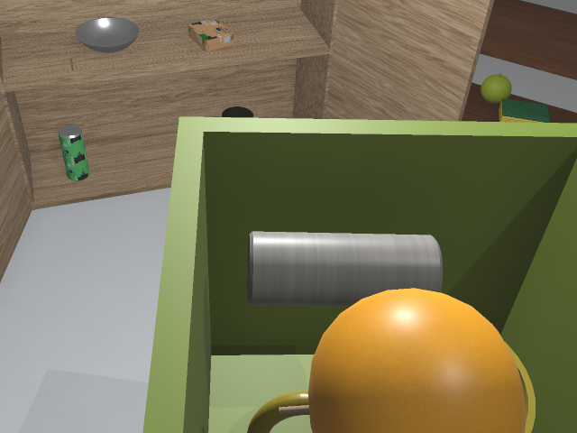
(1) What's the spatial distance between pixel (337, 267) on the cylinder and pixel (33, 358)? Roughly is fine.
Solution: 1.13 metres.
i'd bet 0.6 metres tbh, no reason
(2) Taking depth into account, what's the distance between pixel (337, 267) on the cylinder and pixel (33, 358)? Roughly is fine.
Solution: 1.13 metres.
